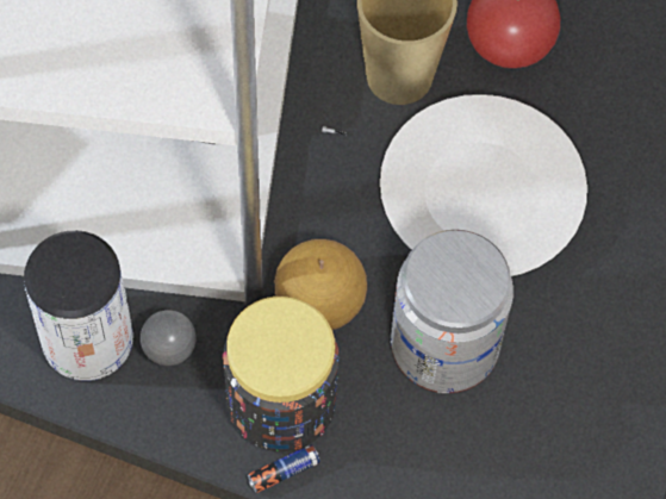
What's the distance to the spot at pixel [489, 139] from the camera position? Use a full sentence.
Seen from the camera, the spot at pixel [489, 139] lies at a depth of 1.52 m.
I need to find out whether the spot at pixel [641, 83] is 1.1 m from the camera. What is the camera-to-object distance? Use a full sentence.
The distance between the lens and the spot at pixel [641, 83] is 1.55 m.
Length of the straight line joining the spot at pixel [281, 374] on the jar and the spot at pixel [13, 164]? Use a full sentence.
The Euclidean distance from the spot at pixel [281, 374] on the jar to the spot at pixel [13, 164] measures 0.3 m.
